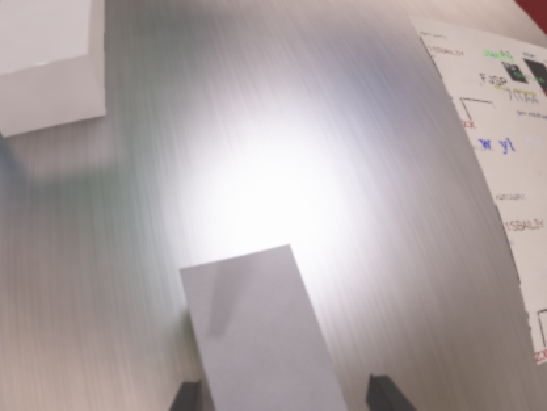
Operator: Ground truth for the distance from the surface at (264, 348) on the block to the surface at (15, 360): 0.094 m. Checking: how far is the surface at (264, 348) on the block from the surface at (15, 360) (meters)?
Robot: It comes to 0.094 m.
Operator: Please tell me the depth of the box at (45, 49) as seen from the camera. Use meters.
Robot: Depth: 0.132 m.
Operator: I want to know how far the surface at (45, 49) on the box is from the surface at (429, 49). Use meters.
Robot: 0.221 m
